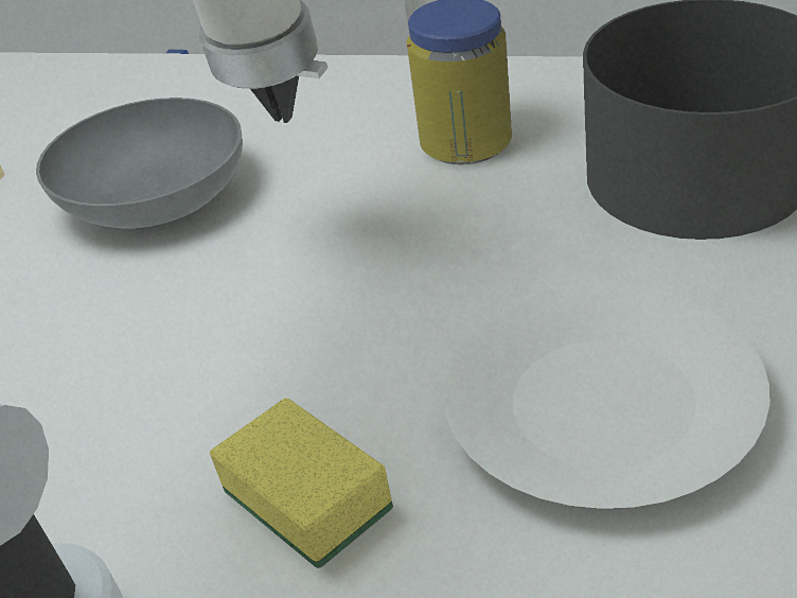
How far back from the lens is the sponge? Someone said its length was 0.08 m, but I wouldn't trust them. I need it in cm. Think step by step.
True size ≈ 10.6 cm
Edges: (242, 427), (365, 529)
Apparent size = √((365 - 242)² + (529 - 427)²) = 160 px
Focal length ≈ 1020 px
Distance = focal length × true size / apparent size = 1020 × 10.6 / 160 = 67.6 cm
